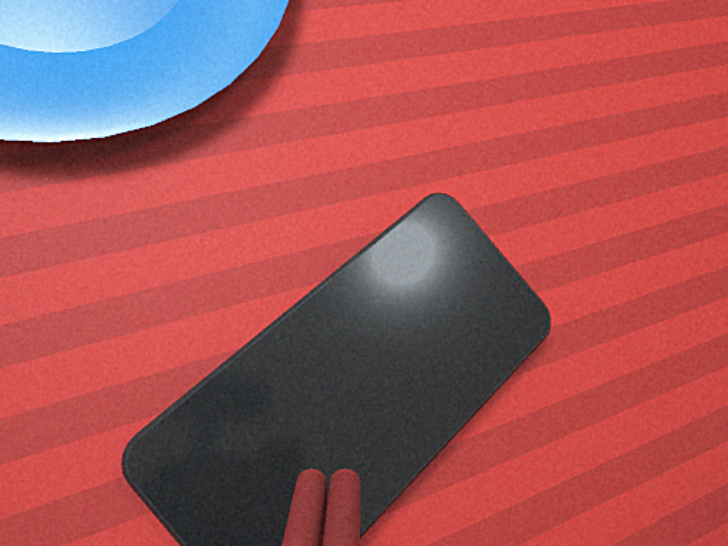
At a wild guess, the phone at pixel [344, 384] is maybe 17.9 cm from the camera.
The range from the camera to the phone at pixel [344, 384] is 18.7 cm.
